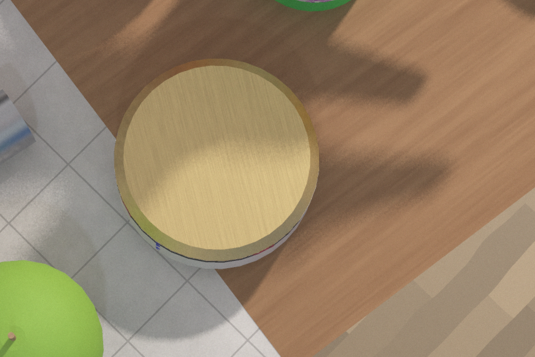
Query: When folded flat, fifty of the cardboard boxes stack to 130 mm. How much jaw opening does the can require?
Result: Somewhere near 84 mm.
